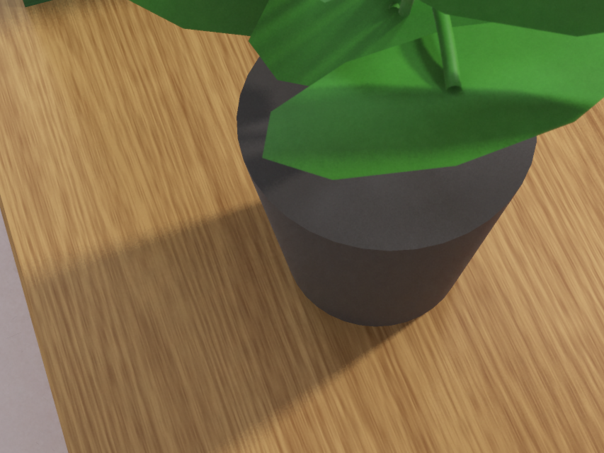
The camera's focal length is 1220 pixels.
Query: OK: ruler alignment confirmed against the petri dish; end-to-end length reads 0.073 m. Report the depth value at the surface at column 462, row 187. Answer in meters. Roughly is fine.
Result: 0.47 m
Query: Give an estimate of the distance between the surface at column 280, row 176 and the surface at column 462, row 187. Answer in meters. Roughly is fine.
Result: 0.07 m
